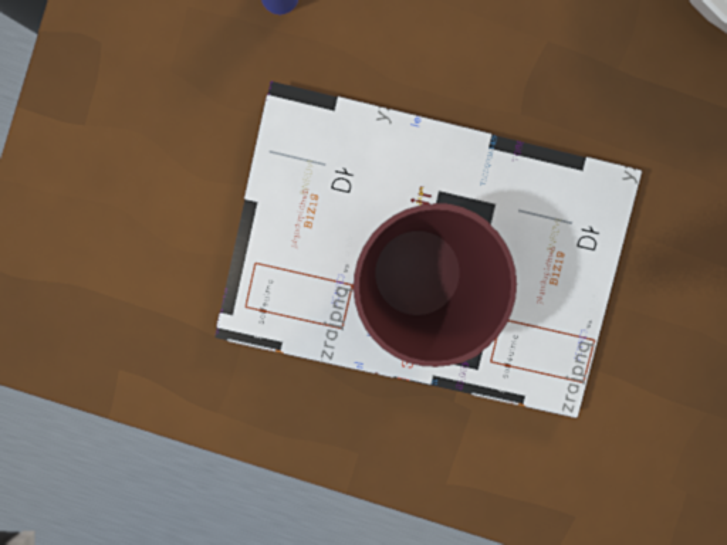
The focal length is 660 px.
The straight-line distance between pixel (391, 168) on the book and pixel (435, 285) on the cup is 3 inches.
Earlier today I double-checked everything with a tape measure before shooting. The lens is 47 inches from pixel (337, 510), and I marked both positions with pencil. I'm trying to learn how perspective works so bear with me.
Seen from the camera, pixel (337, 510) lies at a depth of 47 inches.
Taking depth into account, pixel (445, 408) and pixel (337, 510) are 33.2 inches apart.
